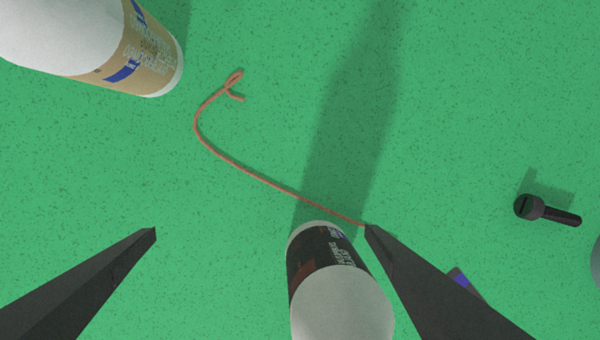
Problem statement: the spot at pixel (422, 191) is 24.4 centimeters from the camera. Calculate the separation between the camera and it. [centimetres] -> 24.4 centimeters.
